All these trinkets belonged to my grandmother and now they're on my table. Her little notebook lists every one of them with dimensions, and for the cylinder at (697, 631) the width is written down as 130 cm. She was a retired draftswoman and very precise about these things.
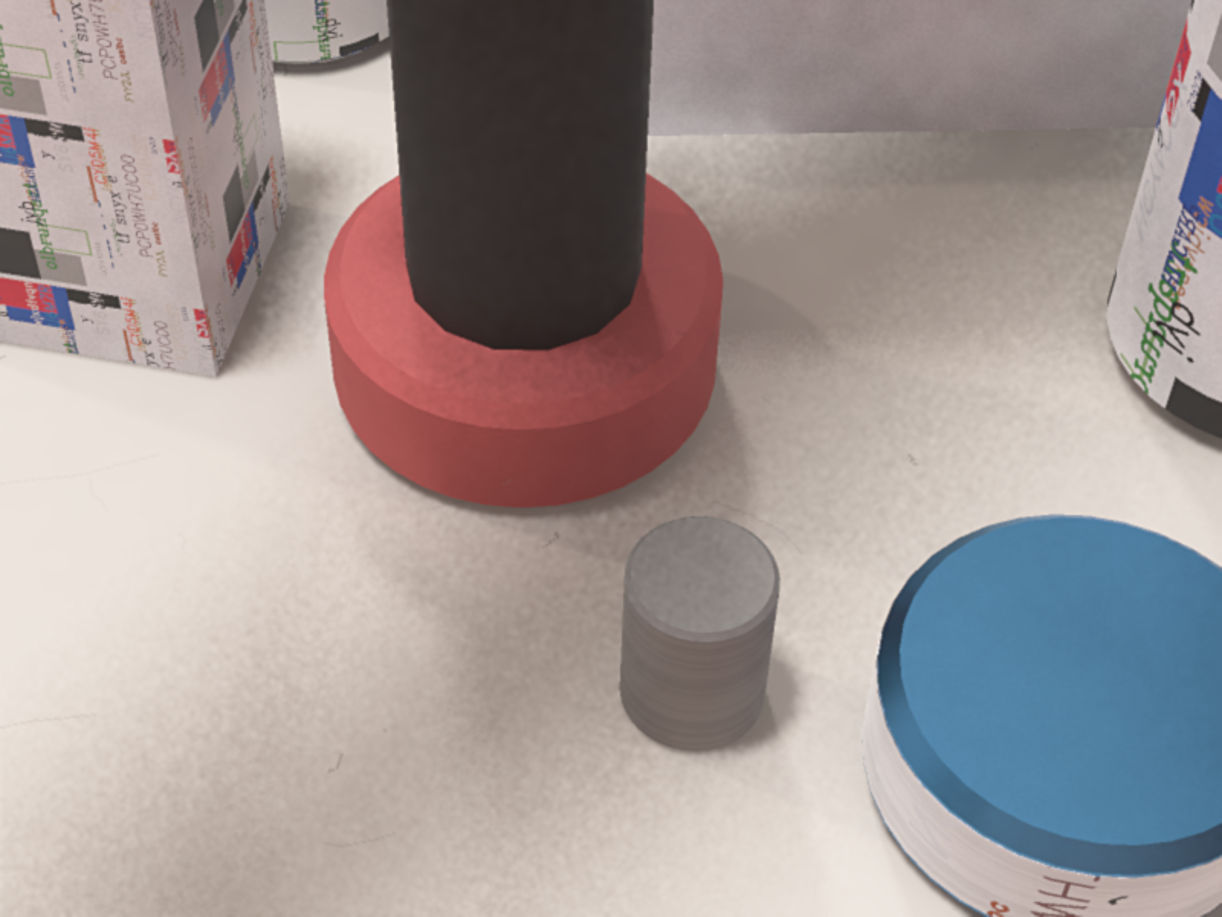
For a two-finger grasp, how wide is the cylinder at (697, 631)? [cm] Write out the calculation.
130 cm can't be right, so I'll go by the picture.
Depth: about 43.3 cm
Edge pixels: (621, 630), (771, 636)
Apparent size = sqrt((771 - 621)^2 + (636 - 630)^2) = 150 px
Focal length: about 2170 px
Real size = depth * apparent size / focal length = 43.3 * 150 / 2170 = 3.0 cm
